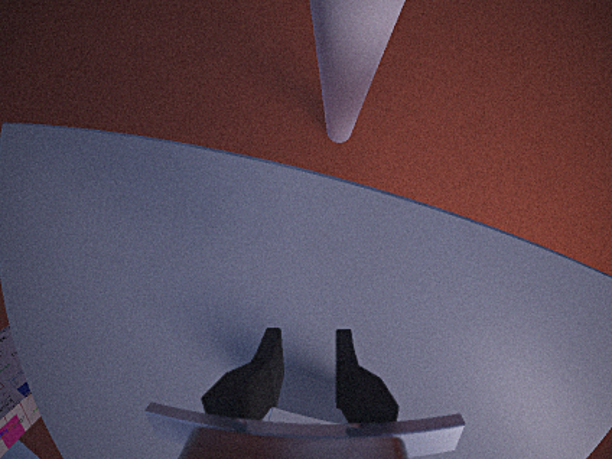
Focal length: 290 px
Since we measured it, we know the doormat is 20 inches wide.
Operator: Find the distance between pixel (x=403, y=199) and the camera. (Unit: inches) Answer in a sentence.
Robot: I'd estimate 6.5 inches.
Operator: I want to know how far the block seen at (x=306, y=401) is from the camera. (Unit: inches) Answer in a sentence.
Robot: The block seen at (x=306, y=401) sits about 6.5 inches away.
